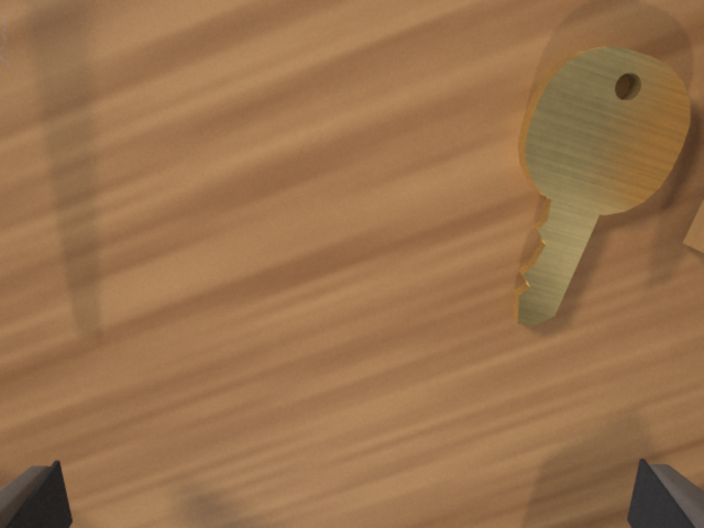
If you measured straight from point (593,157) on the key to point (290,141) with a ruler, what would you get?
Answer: approximately 4.7 centimeters
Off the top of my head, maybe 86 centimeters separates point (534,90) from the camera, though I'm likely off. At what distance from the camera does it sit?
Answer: approximately 8.7 centimeters
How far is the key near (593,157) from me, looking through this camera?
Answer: approximately 8.7 centimeters
